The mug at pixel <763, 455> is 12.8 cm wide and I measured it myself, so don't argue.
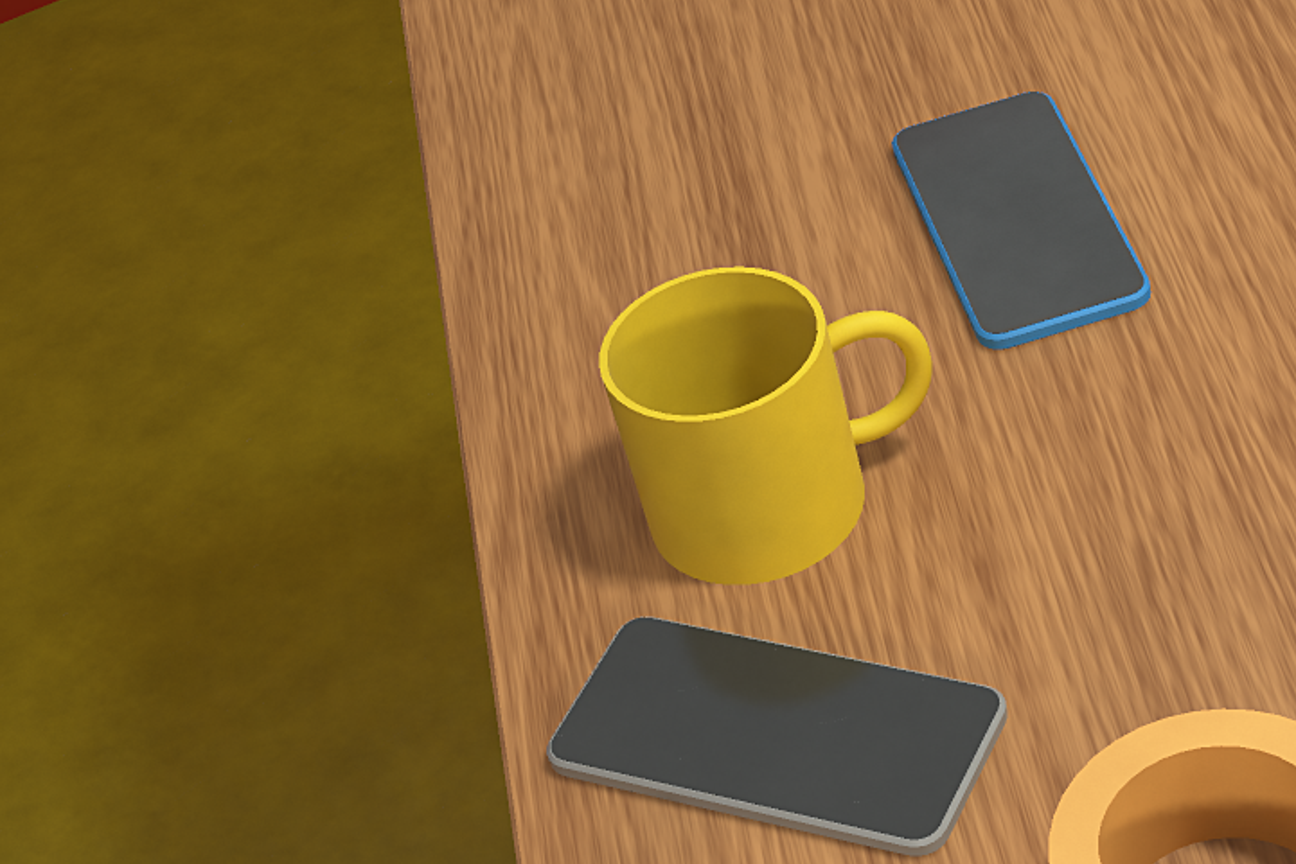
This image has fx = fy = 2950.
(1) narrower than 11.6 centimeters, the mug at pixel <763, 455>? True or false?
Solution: False
